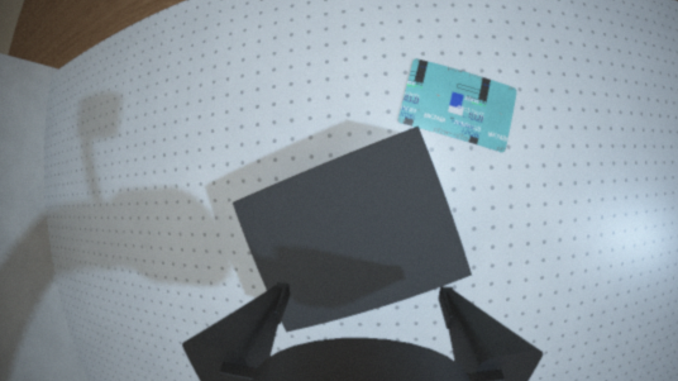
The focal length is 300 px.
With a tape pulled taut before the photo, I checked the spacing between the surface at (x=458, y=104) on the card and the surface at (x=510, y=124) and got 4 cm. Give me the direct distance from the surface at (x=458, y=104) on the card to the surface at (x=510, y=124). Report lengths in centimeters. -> 4 cm
